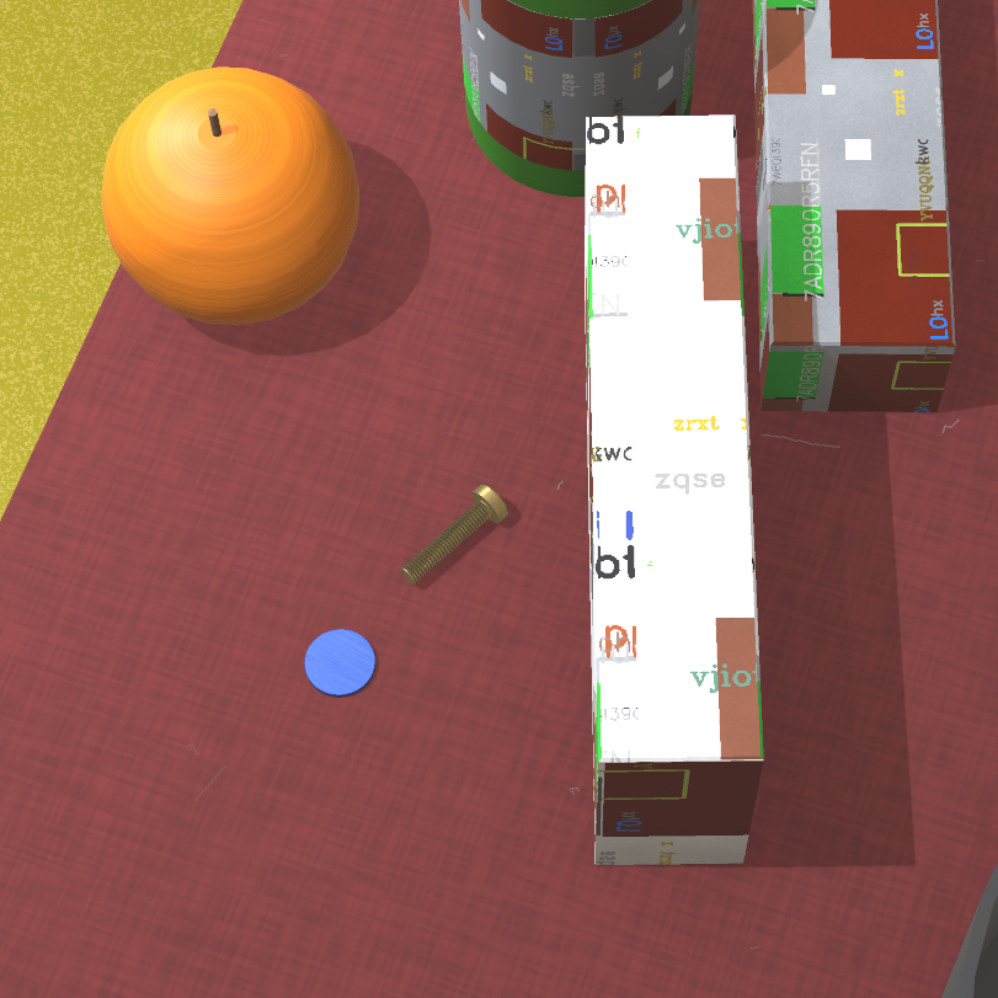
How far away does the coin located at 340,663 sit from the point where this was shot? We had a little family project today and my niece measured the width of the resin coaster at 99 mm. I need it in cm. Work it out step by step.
True size: about 1.9 cm
Opposite edges: (304, 663), (374, 663)
Size in pixels = 374 - 304 = 70 px
Focal length: about 2710 px
Distance = focal length * true size / size in pixels = 2710 * 1.9 / 70 = 73.6 cm
